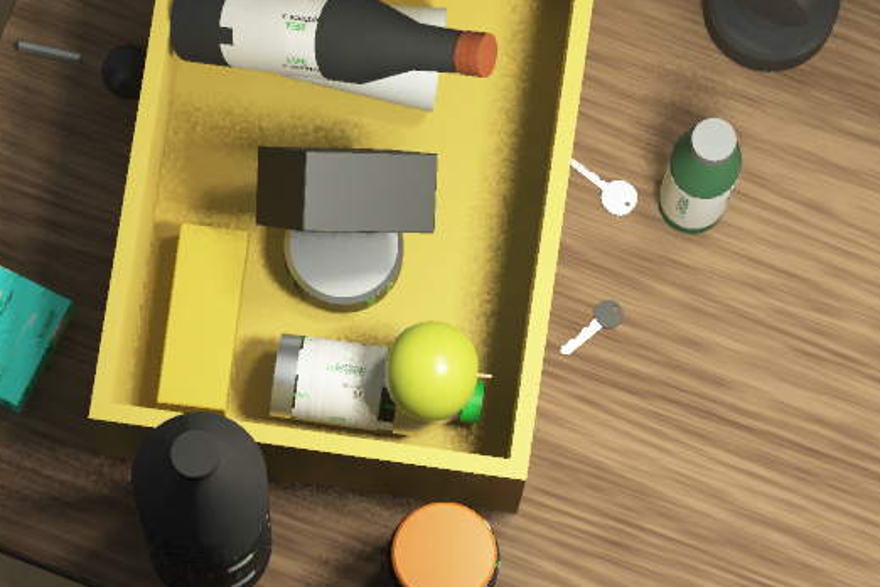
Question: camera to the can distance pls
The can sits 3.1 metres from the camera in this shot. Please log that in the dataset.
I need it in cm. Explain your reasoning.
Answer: Depth = 310.0 cm (from the question)
There's nothing to calculate: the depth is 310.0 cm.
